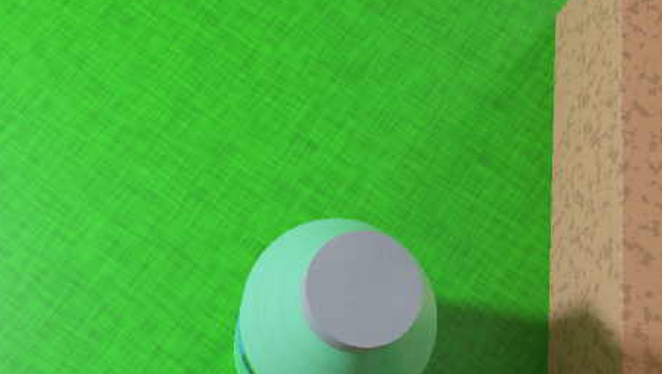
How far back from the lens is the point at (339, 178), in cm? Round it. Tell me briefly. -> It's roughly 35 cm from the lens.
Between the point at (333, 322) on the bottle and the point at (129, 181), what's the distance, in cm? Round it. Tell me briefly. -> Around 17 cm.
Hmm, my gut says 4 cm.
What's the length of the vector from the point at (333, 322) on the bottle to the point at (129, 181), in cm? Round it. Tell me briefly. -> I'd say 17 cm.
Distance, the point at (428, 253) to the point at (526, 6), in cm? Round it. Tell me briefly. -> It comes to 13 cm.
